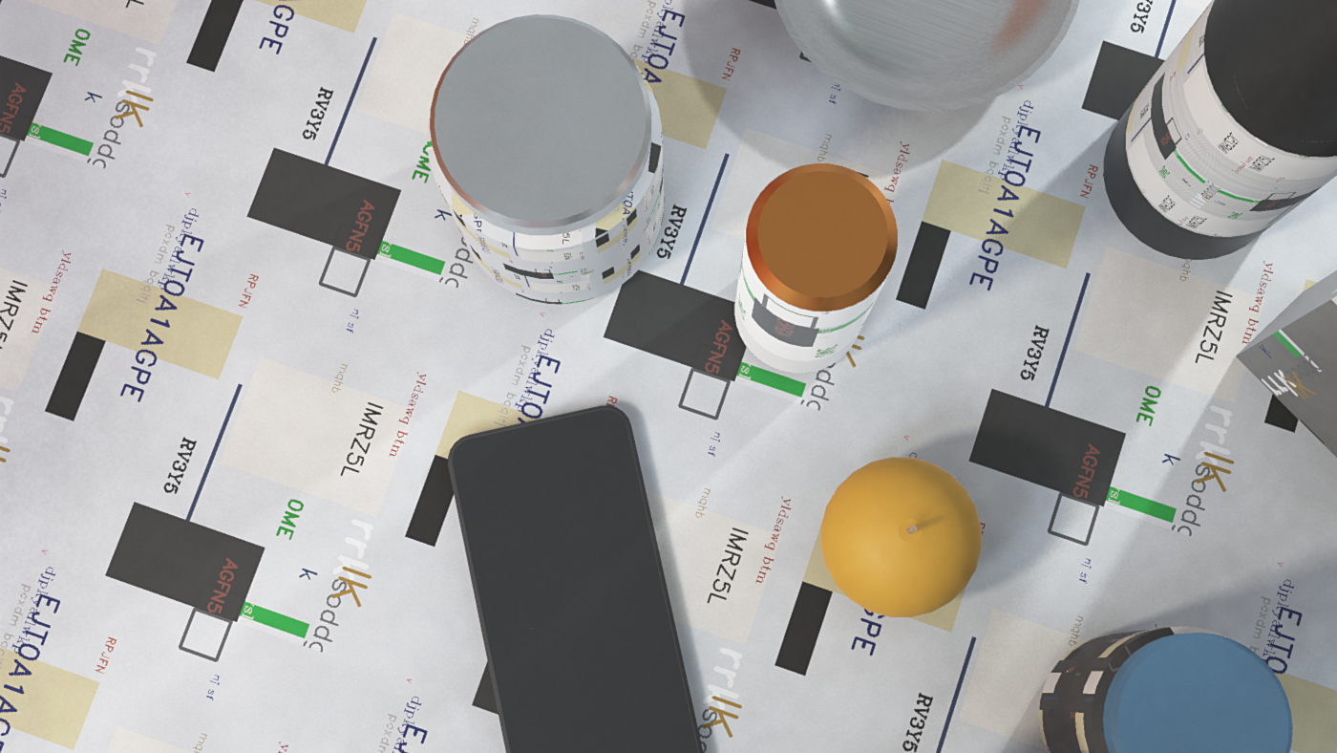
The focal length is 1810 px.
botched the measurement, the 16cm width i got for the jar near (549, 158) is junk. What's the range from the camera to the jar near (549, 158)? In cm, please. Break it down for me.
Physical size ≈ 8.5 cm
Edges: (429, 163), (662, 155)
Size in pixels = √((662 − 429)² + (163 − 155)²) = 233 px
Depth = focal length × physical size ÷ size in pixels = 1810 × 8.5 ÷ 233 = 66.0 cm
